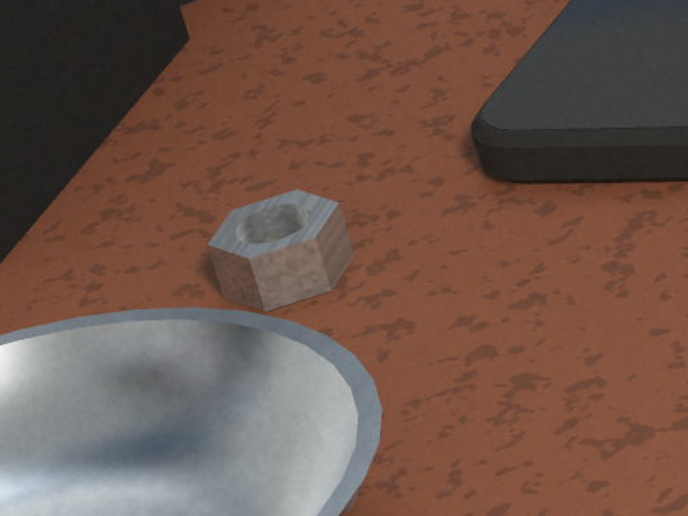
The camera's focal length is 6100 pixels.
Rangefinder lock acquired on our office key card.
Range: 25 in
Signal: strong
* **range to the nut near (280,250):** 32 in.
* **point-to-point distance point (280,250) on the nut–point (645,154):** 2 in.
